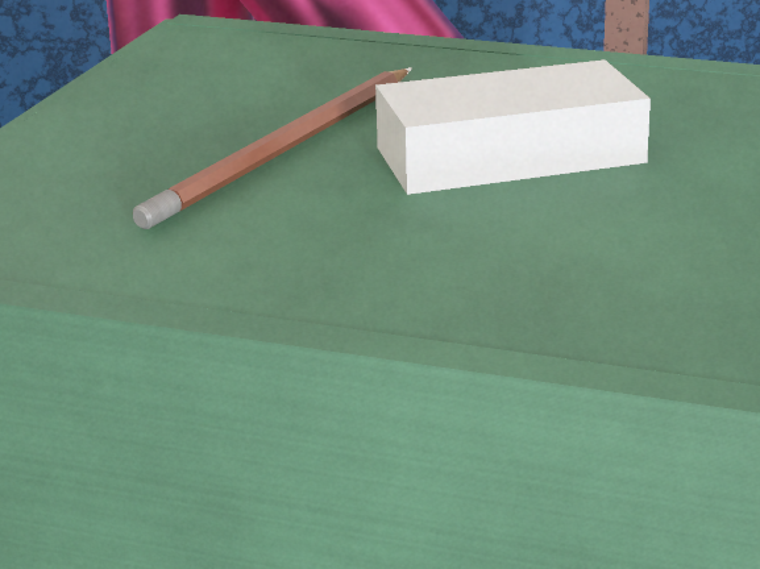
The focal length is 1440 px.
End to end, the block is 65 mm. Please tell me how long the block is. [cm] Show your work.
Actual size = 6.5 cm (from the question)
Answer: 6.5 cm
